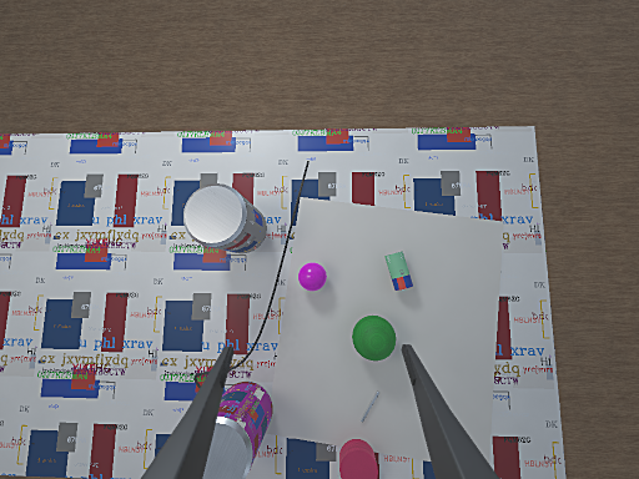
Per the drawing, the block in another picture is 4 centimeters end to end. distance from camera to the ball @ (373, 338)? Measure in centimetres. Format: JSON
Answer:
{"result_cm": 35.2}
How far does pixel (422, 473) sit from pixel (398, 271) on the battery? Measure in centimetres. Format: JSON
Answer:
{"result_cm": 27}
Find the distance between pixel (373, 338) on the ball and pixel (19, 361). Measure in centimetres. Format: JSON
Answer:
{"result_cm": 51.8}
